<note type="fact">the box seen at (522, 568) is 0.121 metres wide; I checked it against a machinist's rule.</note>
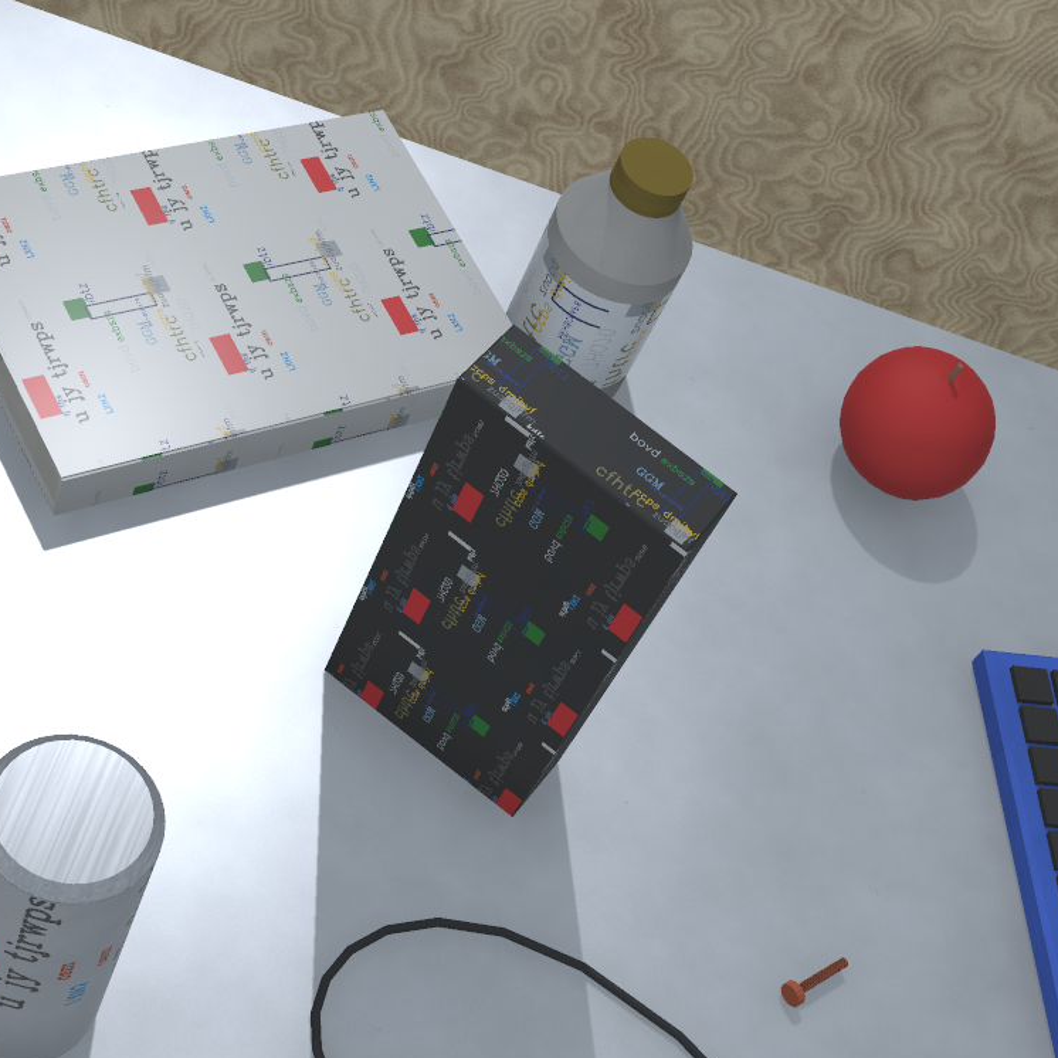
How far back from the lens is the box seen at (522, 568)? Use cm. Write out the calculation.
Actual span ≈ 12.1 cm (from the question)
Endpoints: (403, 497), (632, 650)
Apparent span = √((632 - 403)² + (650 - 497)²) = 275 px
Focal length ≈ 2210 px
Depth = focal length · actual span / apparent span = 2210 · 12.1 / 275 = 97.2 cm
